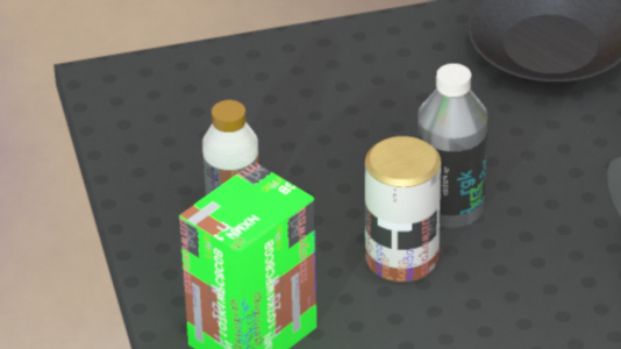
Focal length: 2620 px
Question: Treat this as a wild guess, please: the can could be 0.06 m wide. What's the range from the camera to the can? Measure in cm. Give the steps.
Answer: Actual size: about 6.5 cm
Opposite edges: (365, 208), (439, 208)
Size in the image = 439 - 365 = 74 px
Distance = focal length * actual size / size in the image = 2620 * 6.5 / 74 = 230.1 cm
